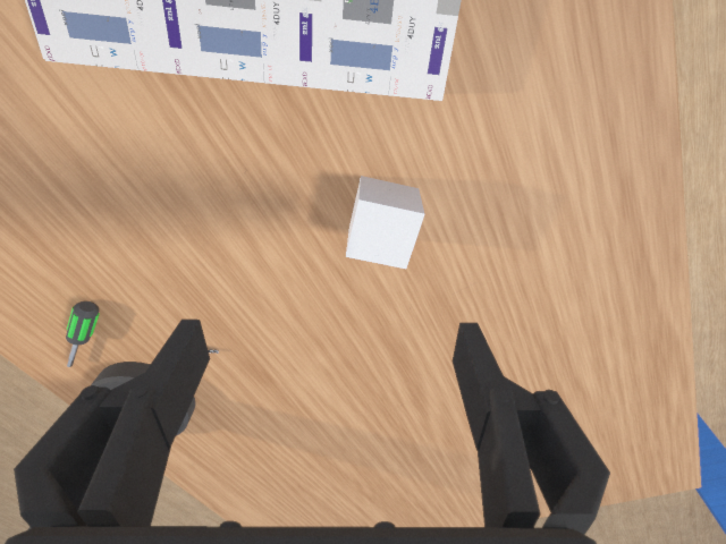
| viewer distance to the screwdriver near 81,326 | 305 mm |
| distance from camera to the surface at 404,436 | 398 mm |
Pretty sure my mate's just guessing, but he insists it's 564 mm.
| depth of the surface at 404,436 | 398 mm |
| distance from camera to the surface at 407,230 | 228 mm |
